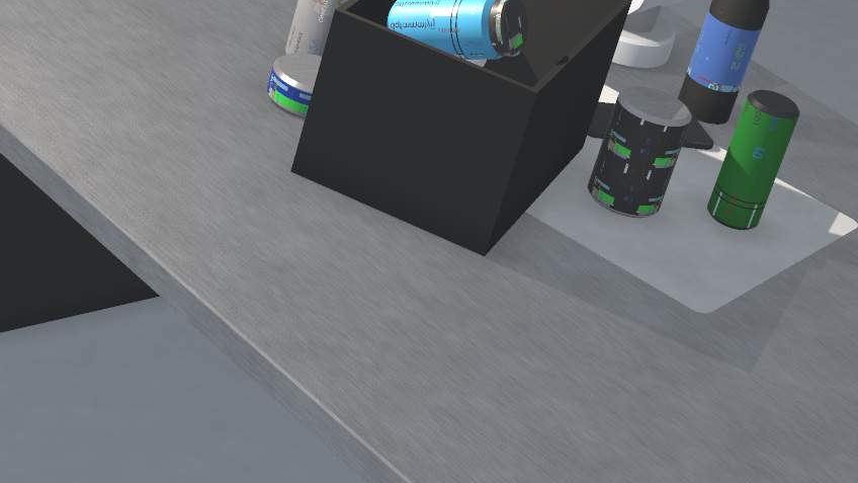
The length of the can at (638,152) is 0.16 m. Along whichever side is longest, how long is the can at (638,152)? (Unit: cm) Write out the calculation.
True size ≈ 16.0 cm (from the question)
There's nothing to calculate: the length is 16.0 cm.
